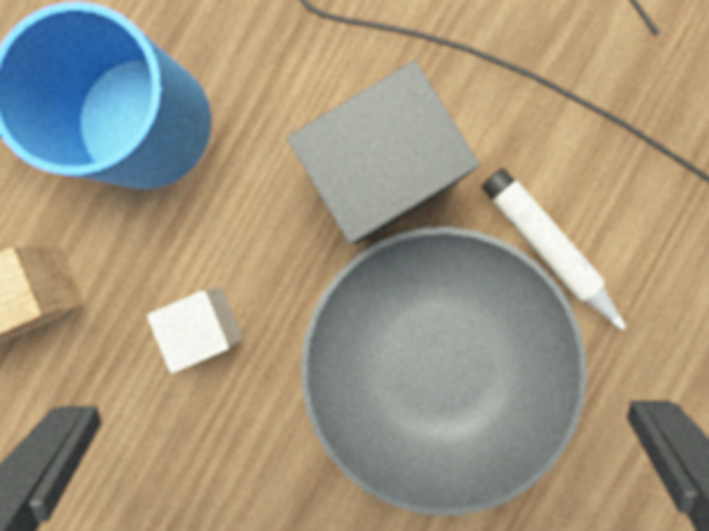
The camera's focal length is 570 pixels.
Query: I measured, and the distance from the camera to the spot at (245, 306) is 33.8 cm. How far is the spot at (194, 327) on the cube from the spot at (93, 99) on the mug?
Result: 14.8 cm.
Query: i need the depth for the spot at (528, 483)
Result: 29.8 cm.
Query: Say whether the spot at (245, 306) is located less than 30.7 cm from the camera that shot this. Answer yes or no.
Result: No.
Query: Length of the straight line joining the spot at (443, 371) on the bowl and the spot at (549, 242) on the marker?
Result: 9.3 cm.
